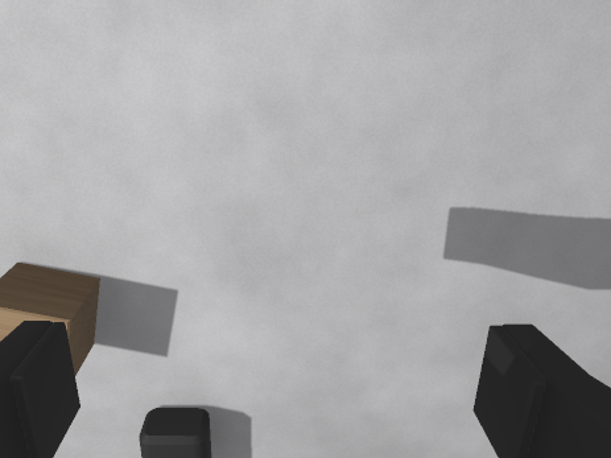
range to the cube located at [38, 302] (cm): 18.1
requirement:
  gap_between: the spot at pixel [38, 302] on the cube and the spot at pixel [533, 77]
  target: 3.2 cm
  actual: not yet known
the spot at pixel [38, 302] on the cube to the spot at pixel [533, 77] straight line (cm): 20.7
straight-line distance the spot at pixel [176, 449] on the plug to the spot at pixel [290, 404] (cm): 5.9
